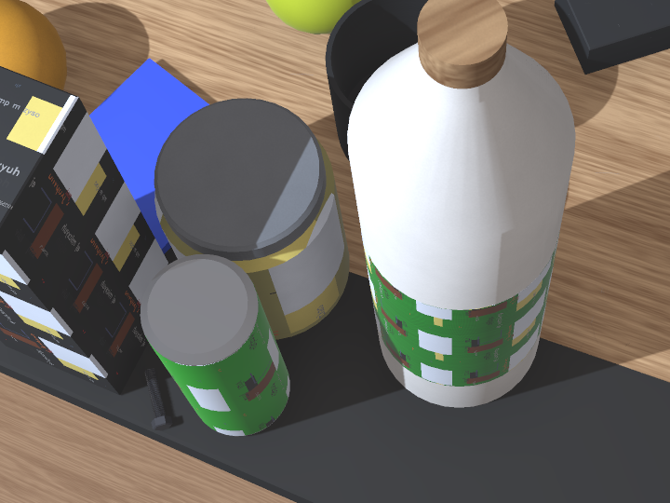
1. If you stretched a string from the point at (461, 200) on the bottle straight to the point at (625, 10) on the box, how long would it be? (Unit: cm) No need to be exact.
33 cm
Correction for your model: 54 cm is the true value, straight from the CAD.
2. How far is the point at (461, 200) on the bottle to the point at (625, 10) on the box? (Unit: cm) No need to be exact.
54 cm
